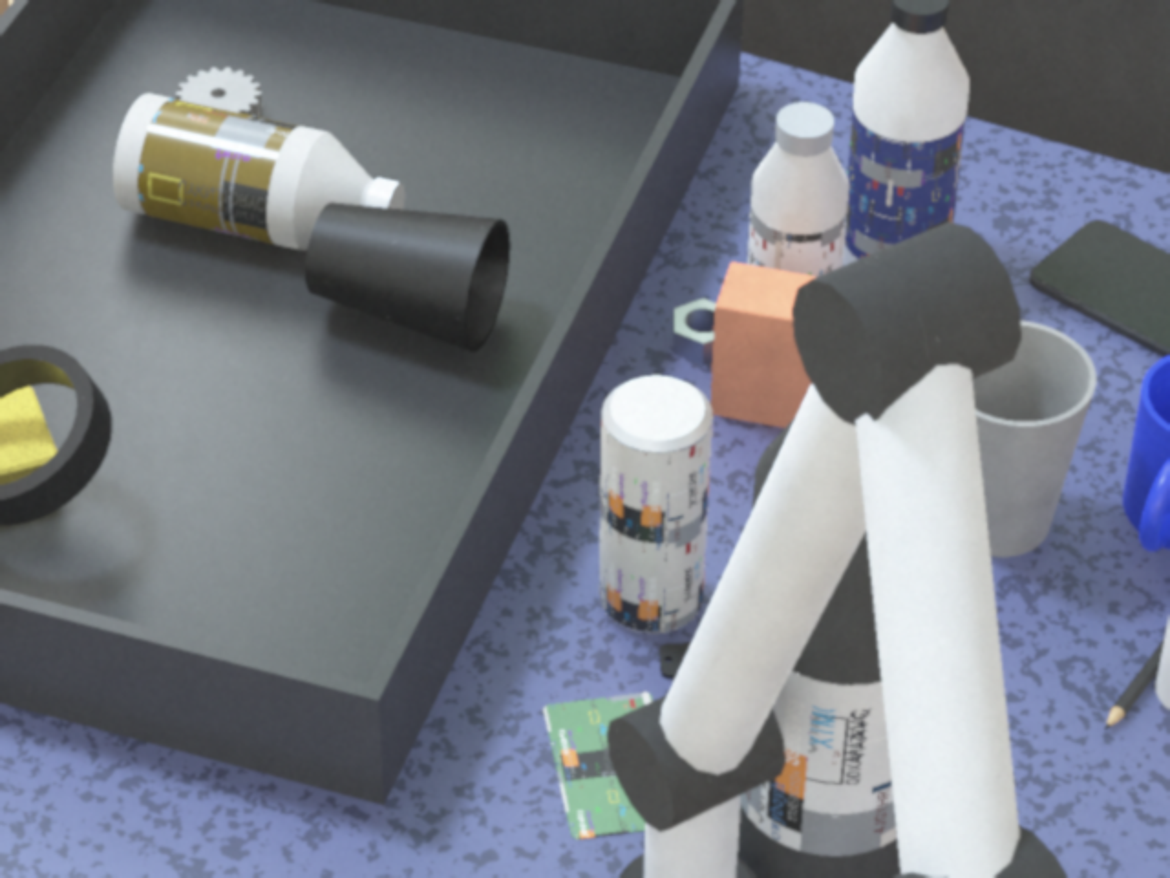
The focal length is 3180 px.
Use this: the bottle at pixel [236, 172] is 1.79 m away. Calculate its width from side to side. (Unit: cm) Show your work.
Depth ≈ 179.0 cm (your figure)
Edge pixels: (246, 237), (272, 121)
Span in the image = sqrt((272 - 246)^2 + (237 - 121)^2) = 119 px
Actual span = depth * span in the image / focal length = 179.0 * 119 / 3180 = 6.7 cm
